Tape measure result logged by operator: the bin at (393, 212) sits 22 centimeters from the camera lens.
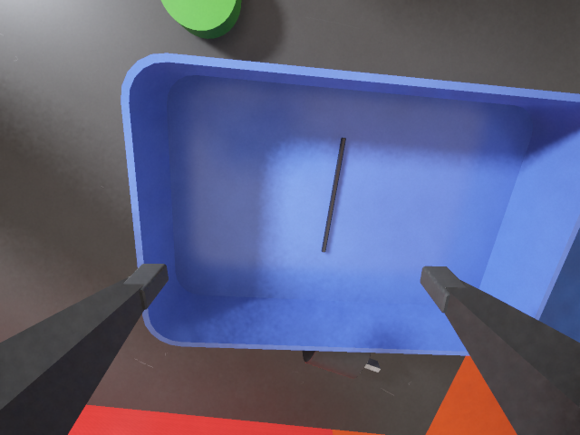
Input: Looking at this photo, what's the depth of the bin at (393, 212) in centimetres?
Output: 22 centimeters
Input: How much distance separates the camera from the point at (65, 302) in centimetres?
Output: about 23.7 centimeters
